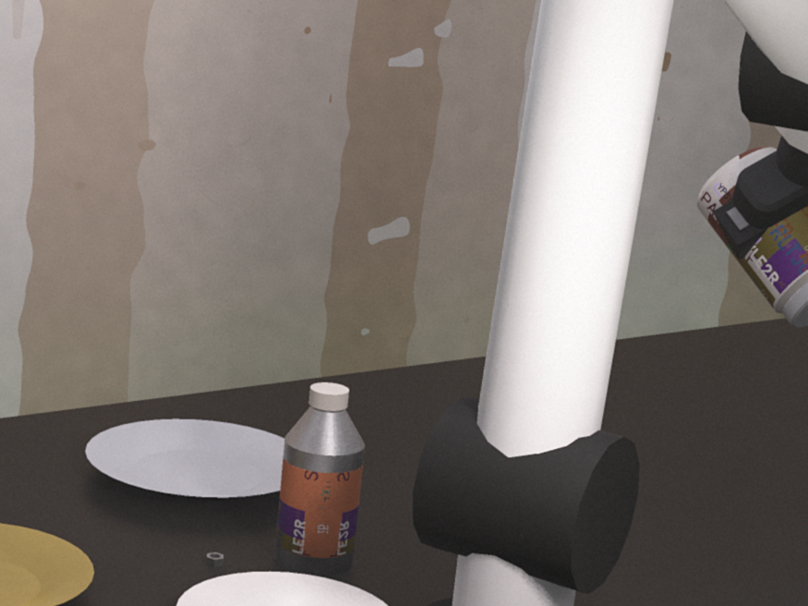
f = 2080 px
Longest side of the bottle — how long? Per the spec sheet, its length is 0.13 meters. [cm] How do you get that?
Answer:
True size = 13.0 cm, as given
There's nothing to calculate: the length is 13.0 cm.
